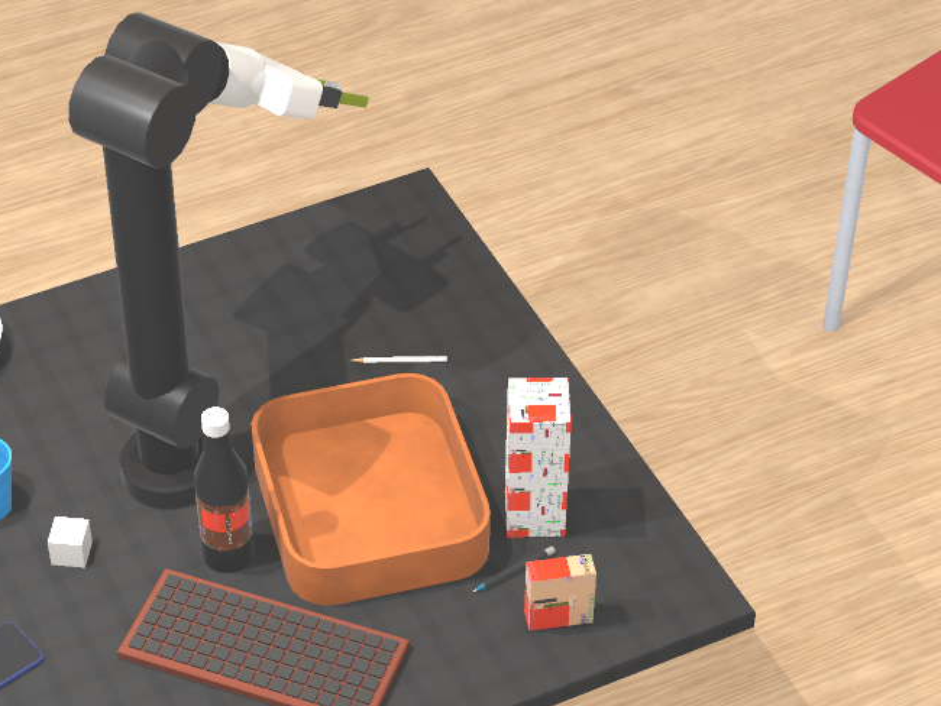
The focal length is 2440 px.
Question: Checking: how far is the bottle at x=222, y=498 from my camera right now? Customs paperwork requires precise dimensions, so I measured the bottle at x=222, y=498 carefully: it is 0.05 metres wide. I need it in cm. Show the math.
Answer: Physical size = 5.0 cm (as stated)
Opposite edges: (195, 492), (248, 487)
Size in pixels = √((248 − 195)² + (492 − 487)²) = 53 px
Depth = focal length × physical size / size in pixels = 2440 × 5.0 / 53 = 230.2 cm
